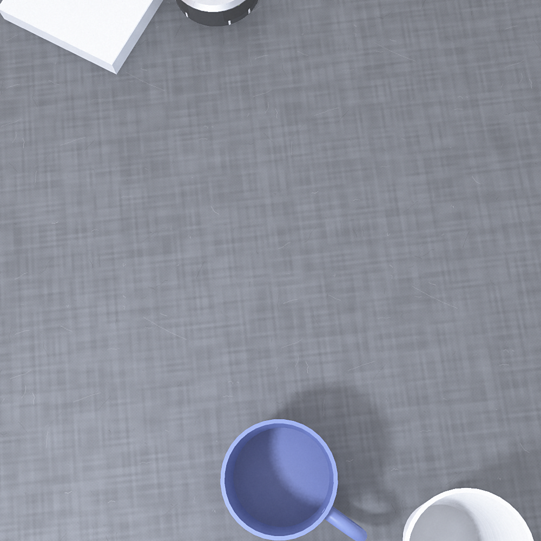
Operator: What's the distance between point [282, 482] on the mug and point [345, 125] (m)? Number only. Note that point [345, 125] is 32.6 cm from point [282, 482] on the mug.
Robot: 0.326
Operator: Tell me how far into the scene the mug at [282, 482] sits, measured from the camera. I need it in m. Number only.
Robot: 0.663
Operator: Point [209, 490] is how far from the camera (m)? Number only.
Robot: 0.668
